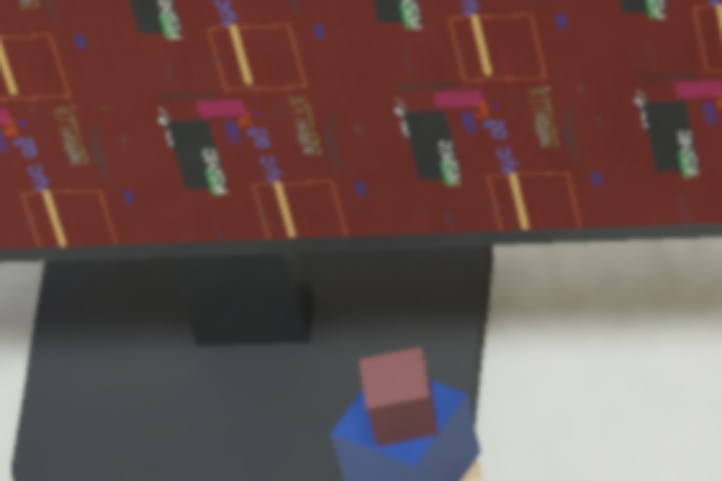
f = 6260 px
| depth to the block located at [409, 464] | 2.71 m |
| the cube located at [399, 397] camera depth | 2.69 m |
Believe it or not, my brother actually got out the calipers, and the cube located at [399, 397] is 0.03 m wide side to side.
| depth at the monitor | 2.9 m |
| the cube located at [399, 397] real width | 0.03 m |
